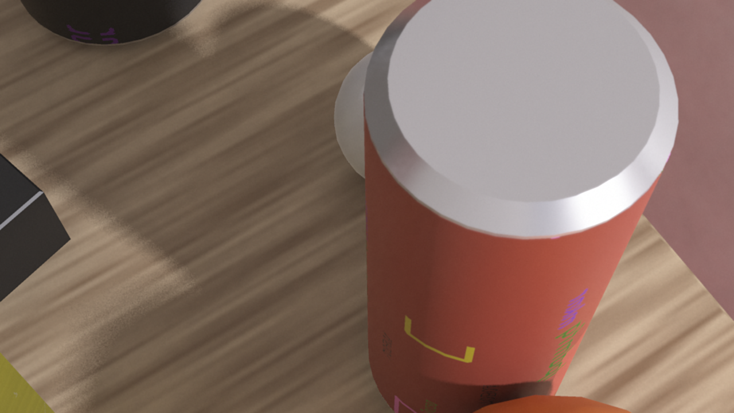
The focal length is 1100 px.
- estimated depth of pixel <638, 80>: 182mm
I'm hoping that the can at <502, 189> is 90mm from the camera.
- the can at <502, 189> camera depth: 173mm
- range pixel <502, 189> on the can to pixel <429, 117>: 17mm
